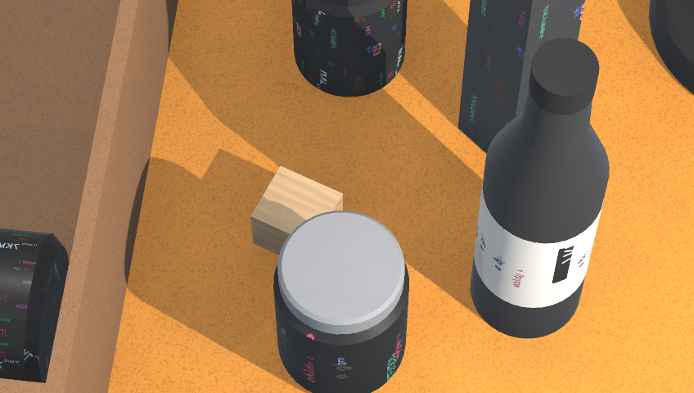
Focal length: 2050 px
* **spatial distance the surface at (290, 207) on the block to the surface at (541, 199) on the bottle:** 179 mm
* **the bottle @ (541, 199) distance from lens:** 968 mm
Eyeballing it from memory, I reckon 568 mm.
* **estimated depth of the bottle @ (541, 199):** 968 mm
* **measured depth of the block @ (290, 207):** 1099 mm
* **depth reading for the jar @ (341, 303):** 1002 mm
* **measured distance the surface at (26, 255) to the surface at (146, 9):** 150 mm
